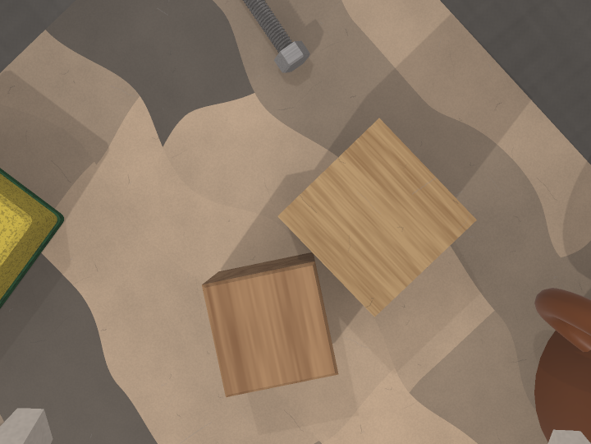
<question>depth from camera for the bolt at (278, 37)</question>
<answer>23.2cm</answer>
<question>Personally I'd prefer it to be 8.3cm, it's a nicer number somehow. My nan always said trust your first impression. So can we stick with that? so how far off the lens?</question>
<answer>23.2cm</answer>
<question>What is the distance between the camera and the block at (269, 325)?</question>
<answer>20.2cm</answer>
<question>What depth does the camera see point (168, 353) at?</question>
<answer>24.6cm</answer>
